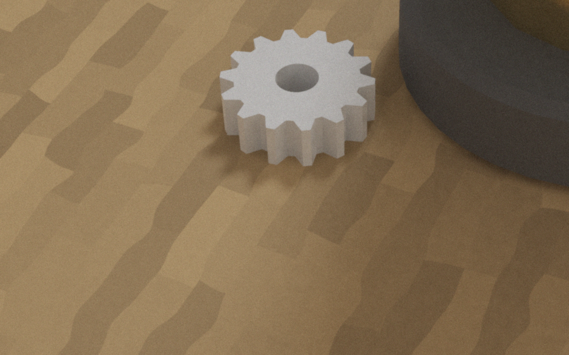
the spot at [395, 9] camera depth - 0.47 metres.
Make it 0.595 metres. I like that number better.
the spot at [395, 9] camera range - 0.47 metres.
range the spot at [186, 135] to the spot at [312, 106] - 0.047 metres.
